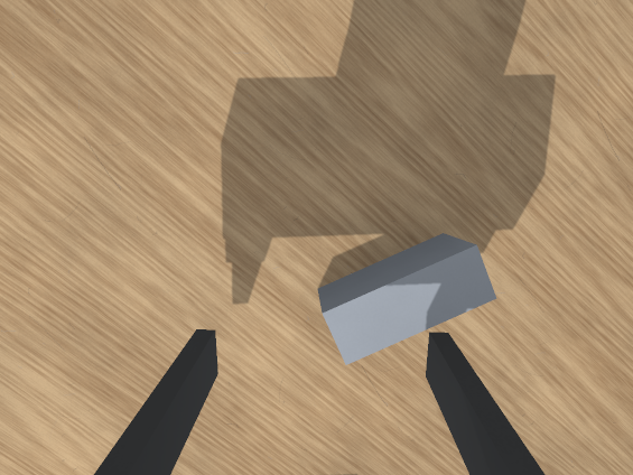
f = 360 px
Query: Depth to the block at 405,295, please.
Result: About 14.5cm
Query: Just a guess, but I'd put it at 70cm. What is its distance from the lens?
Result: About 14.5cm
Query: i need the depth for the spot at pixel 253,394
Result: About 18.4cm
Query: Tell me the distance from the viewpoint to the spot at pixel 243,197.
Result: About 16.9cm
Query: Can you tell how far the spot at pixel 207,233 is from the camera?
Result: About 17.1cm
